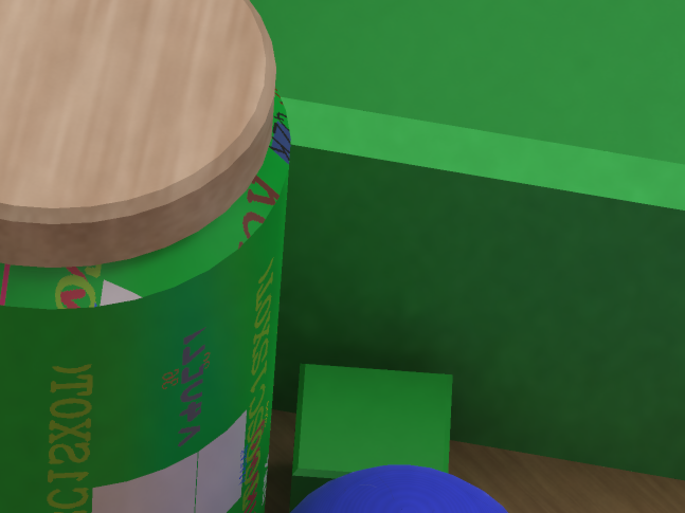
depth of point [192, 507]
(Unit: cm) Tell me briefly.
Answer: 109.4 cm, roughly.
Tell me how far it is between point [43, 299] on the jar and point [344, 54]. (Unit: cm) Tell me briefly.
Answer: Approximately 22.2 cm.
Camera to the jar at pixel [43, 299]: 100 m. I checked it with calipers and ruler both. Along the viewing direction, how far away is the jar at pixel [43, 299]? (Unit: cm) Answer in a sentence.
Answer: Roughly 104 cm. The 100 m figure must have the wrong number or unit.
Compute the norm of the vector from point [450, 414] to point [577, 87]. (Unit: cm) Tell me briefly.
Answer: Somewhere around 13 cm.
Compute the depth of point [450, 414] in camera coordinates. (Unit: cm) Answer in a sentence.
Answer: Point [450, 414] sits about 114 cm away.
